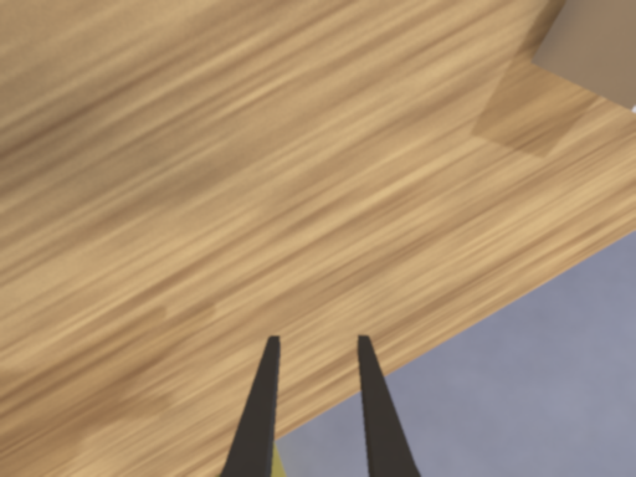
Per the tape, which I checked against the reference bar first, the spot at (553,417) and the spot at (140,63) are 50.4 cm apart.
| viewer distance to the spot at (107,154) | 12.8 cm |
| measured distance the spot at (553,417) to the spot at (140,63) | 50.4 cm |
